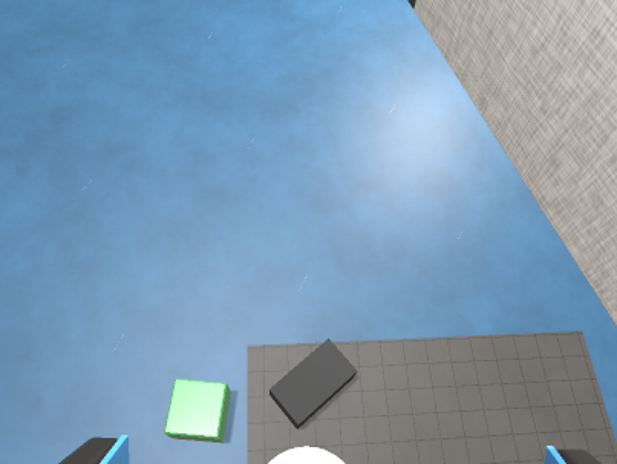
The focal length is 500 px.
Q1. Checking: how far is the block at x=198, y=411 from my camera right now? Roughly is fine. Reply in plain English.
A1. Approximately 41 cm.

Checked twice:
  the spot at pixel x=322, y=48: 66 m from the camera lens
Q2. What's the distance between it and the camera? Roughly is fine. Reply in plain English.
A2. That 66 m doesn't fit this picture. I'd estimate 66 cm.

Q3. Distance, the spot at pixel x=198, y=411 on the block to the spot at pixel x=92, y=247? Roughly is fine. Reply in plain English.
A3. Just about 21 cm.

